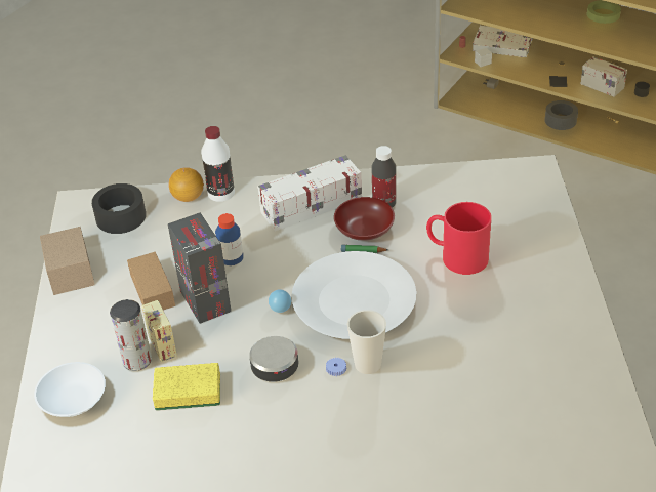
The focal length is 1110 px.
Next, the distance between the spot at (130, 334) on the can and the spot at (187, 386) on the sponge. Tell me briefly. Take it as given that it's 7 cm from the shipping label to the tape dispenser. Approximately 13 cm.
